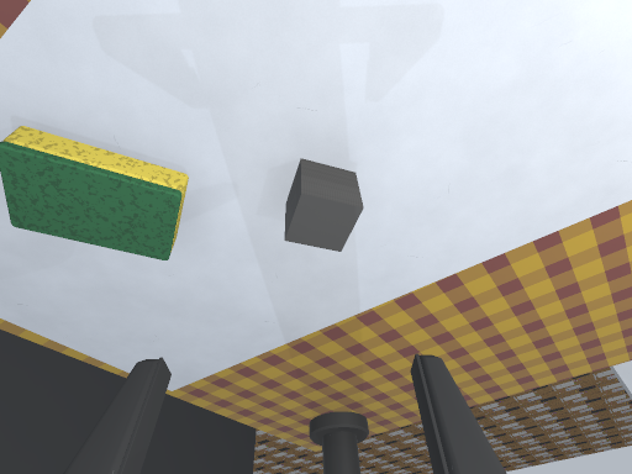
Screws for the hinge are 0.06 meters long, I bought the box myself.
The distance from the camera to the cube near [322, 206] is 0.214 meters.
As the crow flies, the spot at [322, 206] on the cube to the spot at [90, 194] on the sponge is 0.141 meters.
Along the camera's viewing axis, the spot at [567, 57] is 0.199 meters out.
